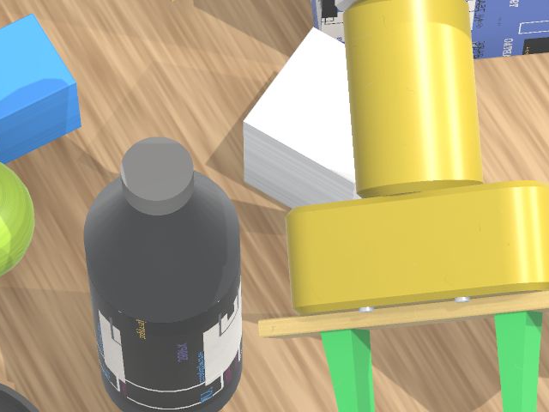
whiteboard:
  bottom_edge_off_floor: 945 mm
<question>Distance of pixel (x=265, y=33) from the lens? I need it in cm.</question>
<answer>142.9</answer>
